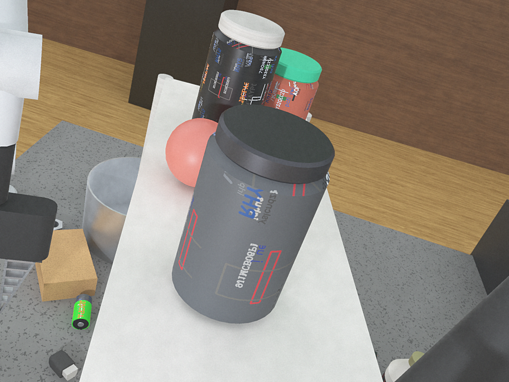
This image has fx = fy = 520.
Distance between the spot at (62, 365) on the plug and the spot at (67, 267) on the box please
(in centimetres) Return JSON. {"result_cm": 17.2}
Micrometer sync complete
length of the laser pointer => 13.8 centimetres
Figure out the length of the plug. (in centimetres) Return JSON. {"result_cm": 4.2}
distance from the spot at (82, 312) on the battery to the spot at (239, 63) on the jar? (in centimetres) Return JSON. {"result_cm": 48.8}
